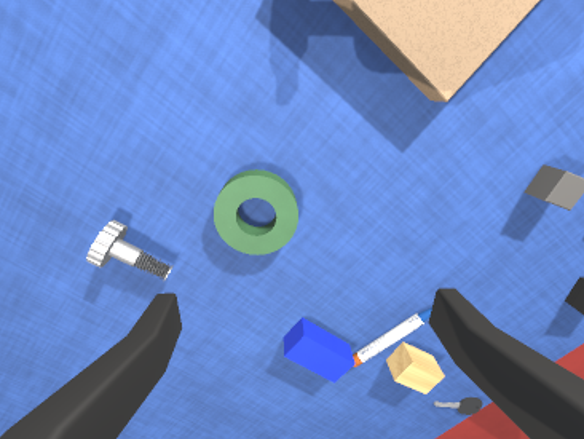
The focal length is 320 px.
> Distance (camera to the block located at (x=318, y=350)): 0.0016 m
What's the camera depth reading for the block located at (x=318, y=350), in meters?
Roughly 0.294 m. The 0.0016 m figure must have the wrong number or unit.
